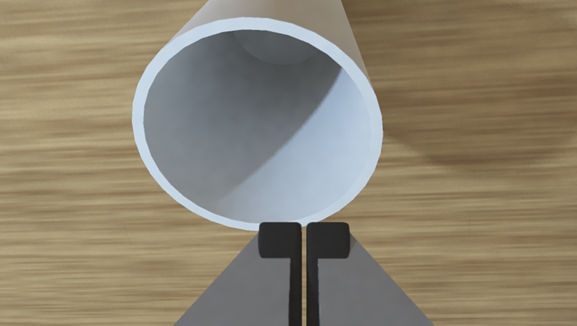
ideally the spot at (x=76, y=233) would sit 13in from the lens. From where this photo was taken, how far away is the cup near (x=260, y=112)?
about 8.3in

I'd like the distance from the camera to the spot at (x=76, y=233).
about 12in

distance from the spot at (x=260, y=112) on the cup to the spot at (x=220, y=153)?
about 1.2in

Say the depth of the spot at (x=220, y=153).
about 7.4in

